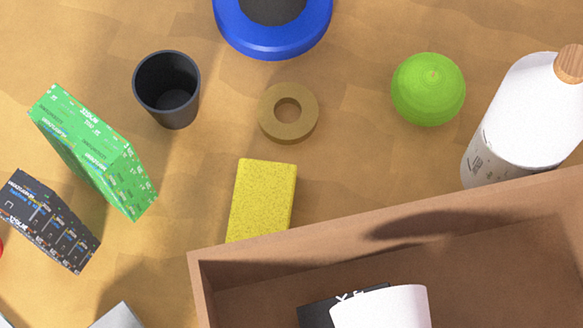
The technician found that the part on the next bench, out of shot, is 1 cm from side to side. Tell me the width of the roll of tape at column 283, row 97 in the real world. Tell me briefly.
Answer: About 6.9 cm across.
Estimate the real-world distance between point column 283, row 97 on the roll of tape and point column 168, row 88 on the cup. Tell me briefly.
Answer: About 13.3 cm apart.
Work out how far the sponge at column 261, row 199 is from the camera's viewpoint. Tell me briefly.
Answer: Looks like 97.3 cm.
